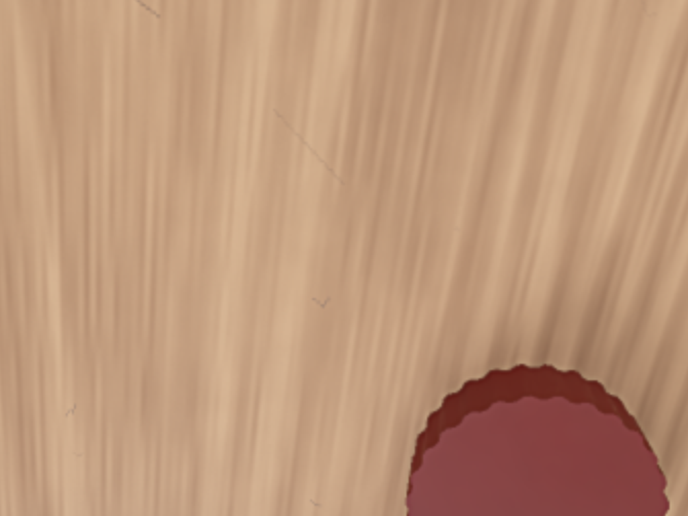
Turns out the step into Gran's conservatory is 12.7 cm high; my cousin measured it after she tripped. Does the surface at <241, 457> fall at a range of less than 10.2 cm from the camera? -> No
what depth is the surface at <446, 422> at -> Approximately 12 cm
